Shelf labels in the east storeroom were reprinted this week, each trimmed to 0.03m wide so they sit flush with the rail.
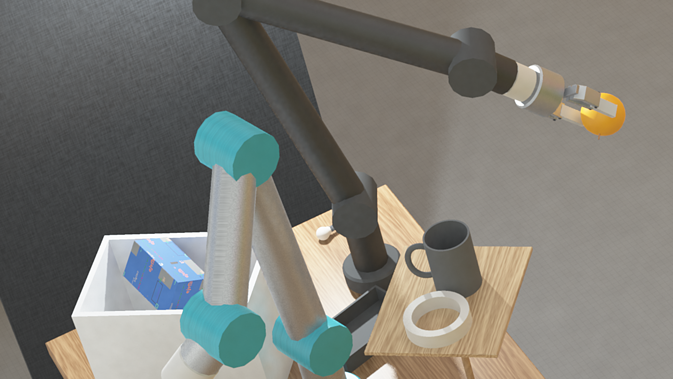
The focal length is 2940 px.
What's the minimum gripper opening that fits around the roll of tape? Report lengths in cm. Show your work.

Distance from the camera ~ 443.9 cm
Edge pixels: (405, 328), (469, 310)
Span in the image = sqrt((469 - 405)**2 + (328 - 310)**2) = 66 px
True span = distance from the camera * span in the image / focal length = 443.9 * 66 / 2940 = 10.0 cm
